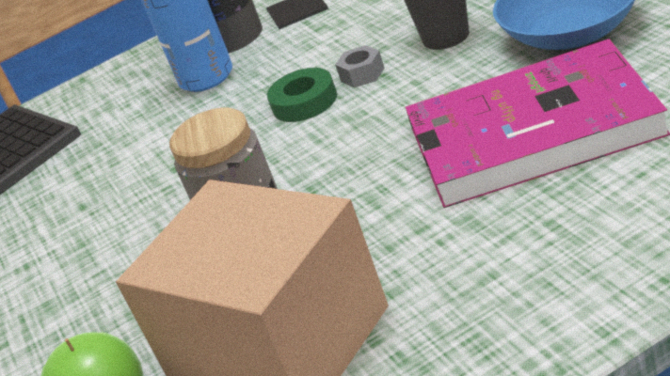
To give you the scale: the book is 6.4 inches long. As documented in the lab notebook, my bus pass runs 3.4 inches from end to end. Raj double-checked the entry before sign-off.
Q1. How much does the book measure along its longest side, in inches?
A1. 6.4 inches

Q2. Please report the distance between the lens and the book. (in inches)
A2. 29.5 inches

